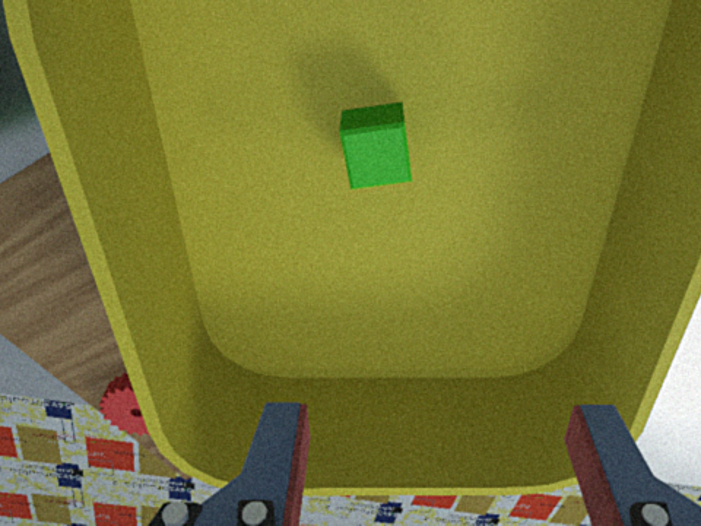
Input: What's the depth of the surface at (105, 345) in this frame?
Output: 319 mm
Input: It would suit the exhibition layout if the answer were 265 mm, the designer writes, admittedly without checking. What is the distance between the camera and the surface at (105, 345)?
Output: 319 mm
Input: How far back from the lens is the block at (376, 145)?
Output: 215 mm
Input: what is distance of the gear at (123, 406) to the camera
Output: 329 mm
